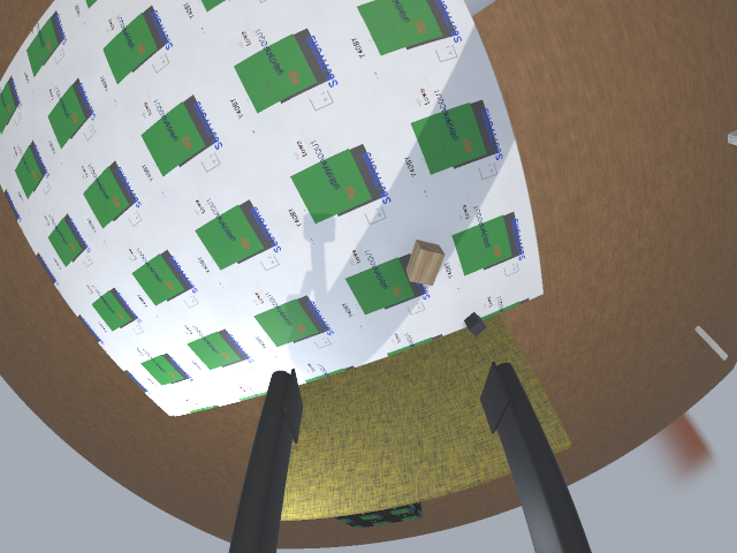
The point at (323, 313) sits 18 inches from the camera.
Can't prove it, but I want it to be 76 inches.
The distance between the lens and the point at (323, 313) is 18 inches.
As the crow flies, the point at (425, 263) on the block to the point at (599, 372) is 84 inches.
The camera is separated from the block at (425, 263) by 16 inches.
